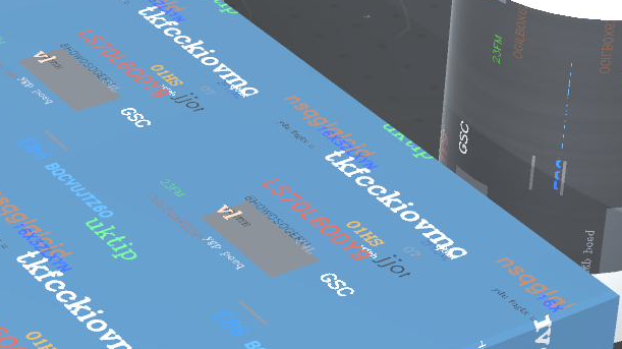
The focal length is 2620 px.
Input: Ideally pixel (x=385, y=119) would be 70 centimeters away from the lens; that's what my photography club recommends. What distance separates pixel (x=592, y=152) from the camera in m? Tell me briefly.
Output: Approximately 0.425 m.
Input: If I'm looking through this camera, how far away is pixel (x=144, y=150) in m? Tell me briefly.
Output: Depth: 0.379 m.
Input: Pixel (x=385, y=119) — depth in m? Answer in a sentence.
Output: Its depth is about 0.507 m.
